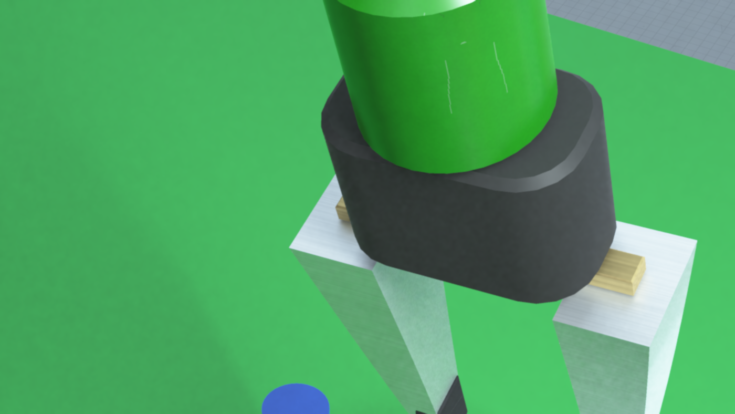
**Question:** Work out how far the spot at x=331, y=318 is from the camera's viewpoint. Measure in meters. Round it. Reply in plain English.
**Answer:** Somewhere near 0.92 m.

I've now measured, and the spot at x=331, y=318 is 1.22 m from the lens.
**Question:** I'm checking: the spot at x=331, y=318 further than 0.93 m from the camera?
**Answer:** Yes

